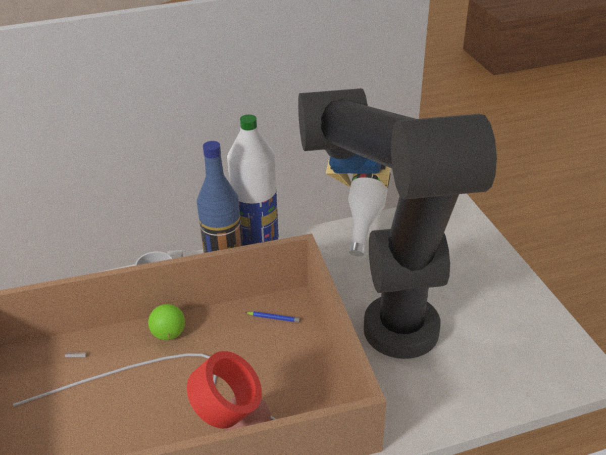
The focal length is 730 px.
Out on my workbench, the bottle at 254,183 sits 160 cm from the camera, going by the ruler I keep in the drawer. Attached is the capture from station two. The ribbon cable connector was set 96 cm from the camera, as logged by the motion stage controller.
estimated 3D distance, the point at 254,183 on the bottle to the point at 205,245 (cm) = 18
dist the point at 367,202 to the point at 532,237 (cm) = 168
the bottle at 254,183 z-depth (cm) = 160
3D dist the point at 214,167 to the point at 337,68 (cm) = 64
